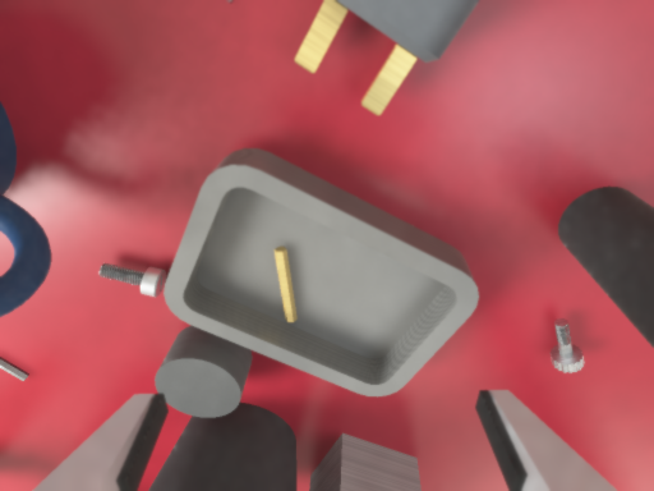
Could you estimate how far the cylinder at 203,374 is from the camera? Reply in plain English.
Depth: 0.167 meters.
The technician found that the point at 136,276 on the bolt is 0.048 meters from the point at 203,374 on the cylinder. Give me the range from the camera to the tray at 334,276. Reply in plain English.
The camera is 0.159 meters from the tray at 334,276.
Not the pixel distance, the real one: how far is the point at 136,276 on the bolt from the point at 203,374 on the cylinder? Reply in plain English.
0.048 meters
